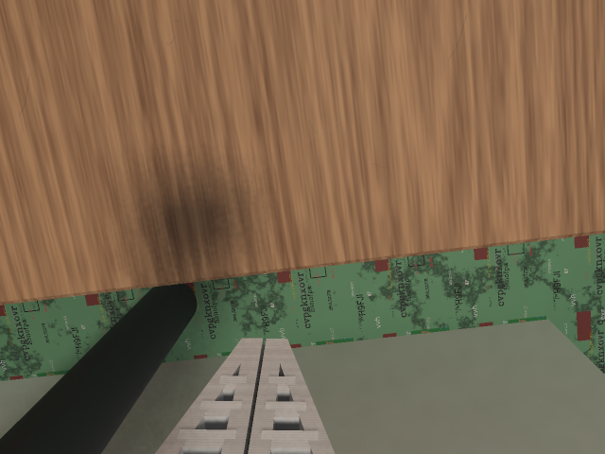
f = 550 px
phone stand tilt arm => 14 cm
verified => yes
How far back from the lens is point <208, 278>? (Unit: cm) 24 cm
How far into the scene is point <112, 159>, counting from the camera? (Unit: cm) 23 cm
